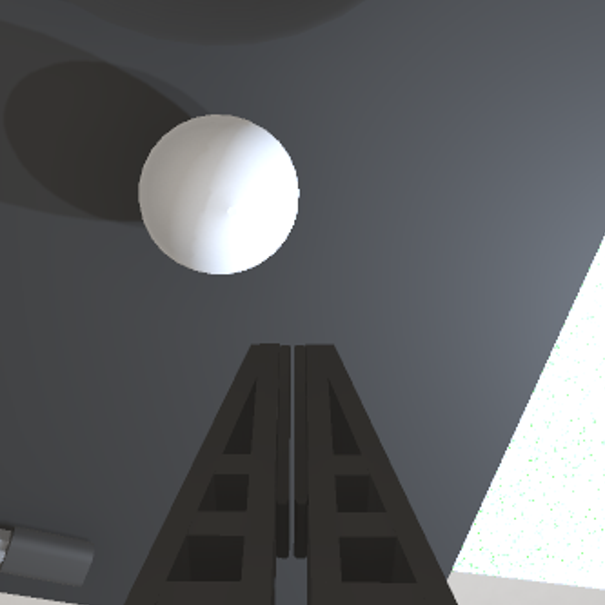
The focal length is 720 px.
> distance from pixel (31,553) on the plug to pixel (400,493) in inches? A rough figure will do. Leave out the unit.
10
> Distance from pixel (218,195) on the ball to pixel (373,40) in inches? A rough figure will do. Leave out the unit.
4
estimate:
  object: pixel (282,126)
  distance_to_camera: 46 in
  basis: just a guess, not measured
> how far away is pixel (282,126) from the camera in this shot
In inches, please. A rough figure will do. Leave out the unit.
11
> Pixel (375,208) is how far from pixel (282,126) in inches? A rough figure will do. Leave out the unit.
2
